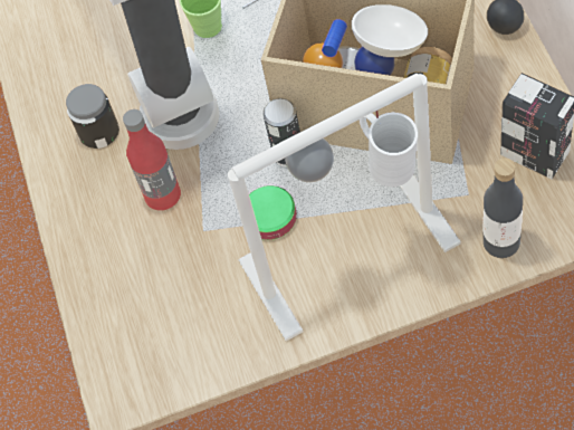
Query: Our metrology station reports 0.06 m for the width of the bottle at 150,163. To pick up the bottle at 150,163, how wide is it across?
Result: 0.06 m
